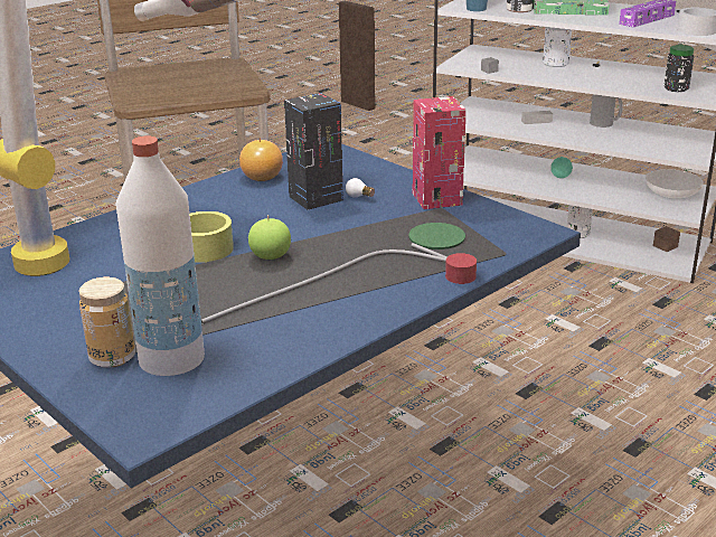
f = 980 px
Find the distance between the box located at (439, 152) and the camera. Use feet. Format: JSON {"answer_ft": 5.5}
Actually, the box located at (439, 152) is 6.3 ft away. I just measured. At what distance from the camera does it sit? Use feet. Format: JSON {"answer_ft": 6.3}
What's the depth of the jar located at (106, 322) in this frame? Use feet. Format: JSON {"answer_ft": 4.7}
